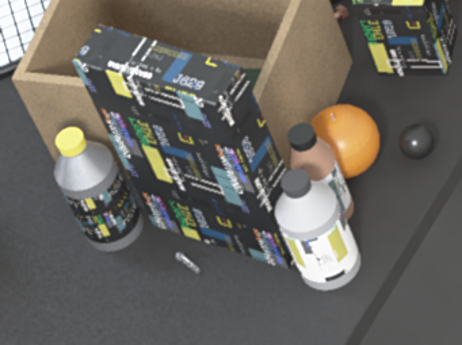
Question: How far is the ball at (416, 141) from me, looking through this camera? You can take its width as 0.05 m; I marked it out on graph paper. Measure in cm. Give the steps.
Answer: Physical span ≈ 5.0 cm (your figure)
Edges: (399, 142), (432, 142)
Span in pixels = 432 − 399 = 33 px
Focal length ≈ 2820 px
Depth = focal length × physical span / span in pixels = 2820 × 5.0 / 33 = 427.3 cm
